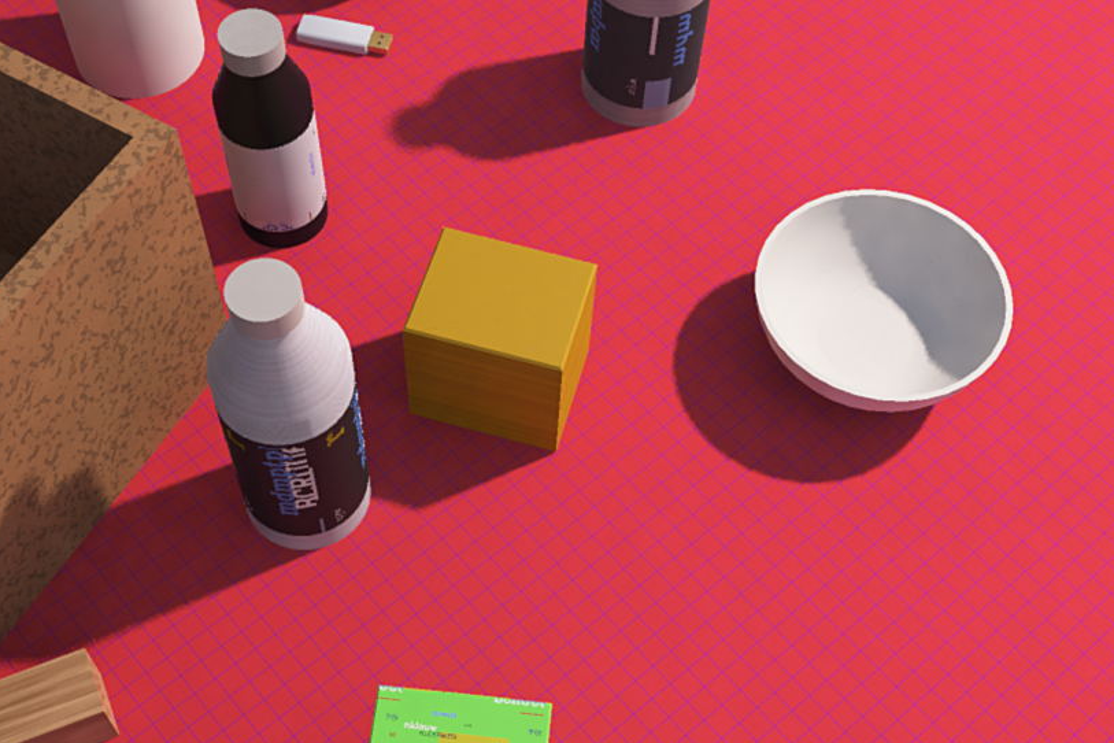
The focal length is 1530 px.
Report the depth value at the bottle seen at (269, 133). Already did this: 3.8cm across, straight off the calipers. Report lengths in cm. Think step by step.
Real span ≈ 3.8 cm (given)
Edge pixels: (219, 136), (314, 120)
Span in pixels = √((314 - 219)² + (136 - 120)²) = 96 px
Depth = focal length · real span / span in pixels = 1530 · 3.8 / 96 = 60.6 cm
